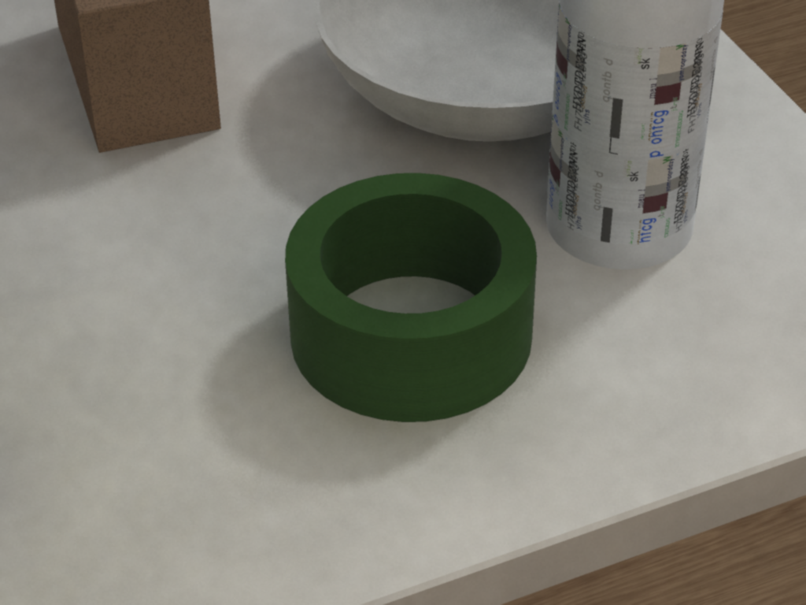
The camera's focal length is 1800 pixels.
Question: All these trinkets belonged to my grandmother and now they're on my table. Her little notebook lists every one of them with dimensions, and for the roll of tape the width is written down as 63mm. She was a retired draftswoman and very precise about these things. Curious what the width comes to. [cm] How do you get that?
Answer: True span: about 6.3 cm, as given
Answer: 6.3 cm
